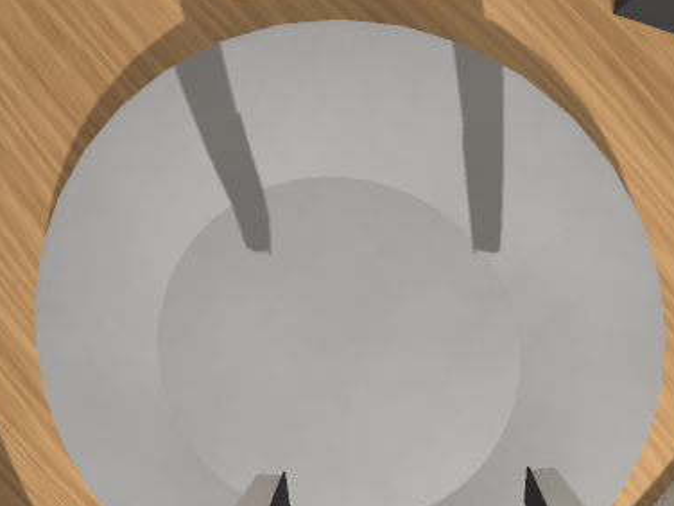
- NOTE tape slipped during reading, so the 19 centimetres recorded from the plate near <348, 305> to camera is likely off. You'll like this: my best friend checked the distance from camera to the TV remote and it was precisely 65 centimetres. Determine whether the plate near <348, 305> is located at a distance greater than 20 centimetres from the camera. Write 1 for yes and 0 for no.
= 0
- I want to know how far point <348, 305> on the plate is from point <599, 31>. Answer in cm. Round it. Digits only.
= 13
